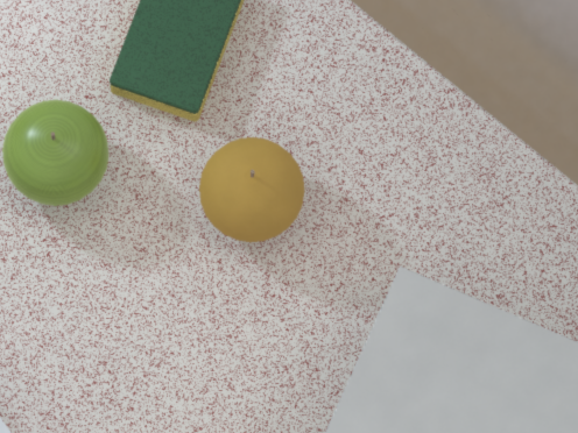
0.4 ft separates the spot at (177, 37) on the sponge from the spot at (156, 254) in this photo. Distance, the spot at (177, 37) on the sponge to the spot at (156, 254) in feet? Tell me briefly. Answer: The spot at (177, 37) on the sponge and the spot at (156, 254) are 0.4 ft apart.
